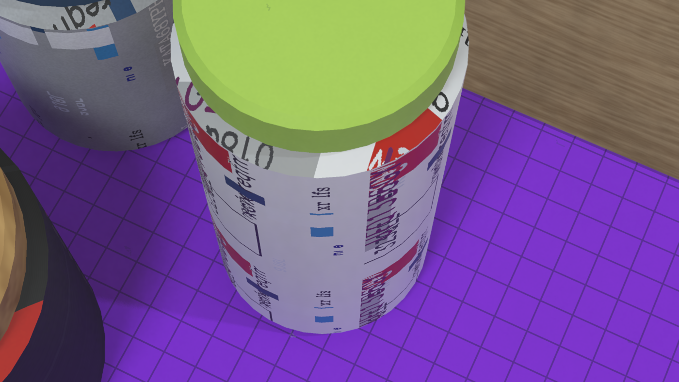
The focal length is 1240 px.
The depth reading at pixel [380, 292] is 34.9 cm.
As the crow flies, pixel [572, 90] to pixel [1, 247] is 95.3 cm.
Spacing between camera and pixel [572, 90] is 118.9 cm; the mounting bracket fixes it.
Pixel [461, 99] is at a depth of 41.4 cm.
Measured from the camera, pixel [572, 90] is 118.9 cm away.
